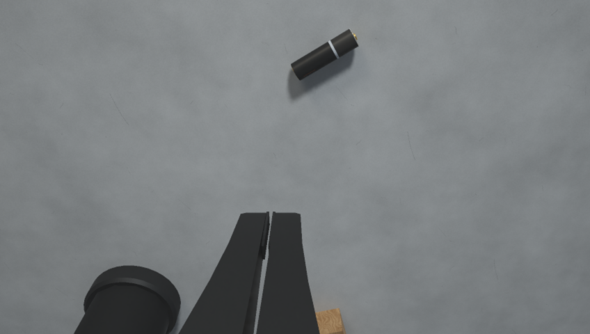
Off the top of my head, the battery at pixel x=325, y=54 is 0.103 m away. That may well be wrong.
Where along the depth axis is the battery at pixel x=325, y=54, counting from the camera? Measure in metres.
0.299

